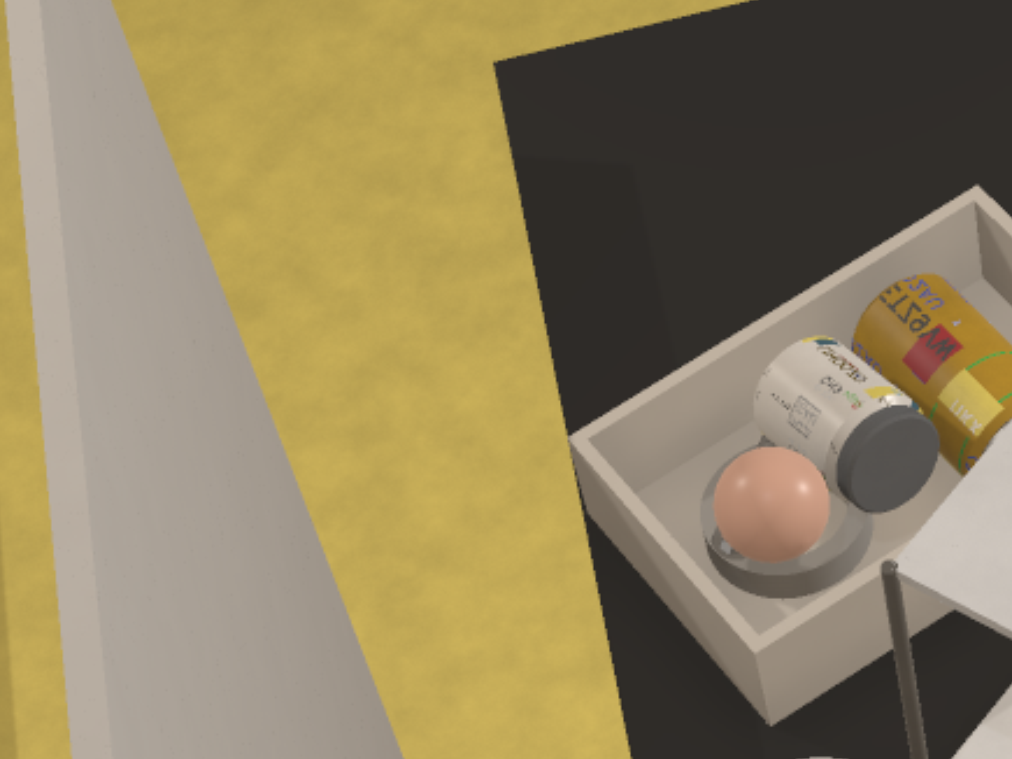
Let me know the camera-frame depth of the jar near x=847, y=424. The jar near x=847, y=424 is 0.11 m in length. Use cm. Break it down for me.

Real size = 11.0 cm (as stated)
Opposite edges: (772, 362), (919, 486)
Size in the image = √((919 − 772)² + (486 − 362)²) = 192 px
Focal length ≈ 3490 px
Depth = focal length × real size / size in the image = 3490 × 11.0 / 192 = 199.9 cm
